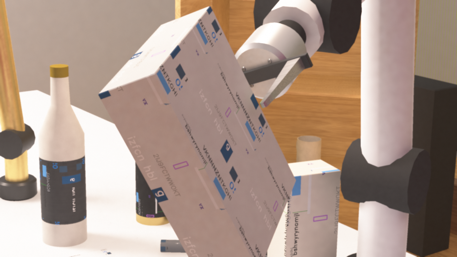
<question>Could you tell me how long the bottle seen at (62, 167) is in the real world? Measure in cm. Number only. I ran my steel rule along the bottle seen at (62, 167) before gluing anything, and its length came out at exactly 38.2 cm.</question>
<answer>38.2</answer>
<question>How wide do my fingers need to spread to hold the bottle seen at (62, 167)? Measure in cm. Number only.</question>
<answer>9.3</answer>
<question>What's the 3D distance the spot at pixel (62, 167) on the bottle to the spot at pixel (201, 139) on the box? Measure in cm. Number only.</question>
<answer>90.1</answer>
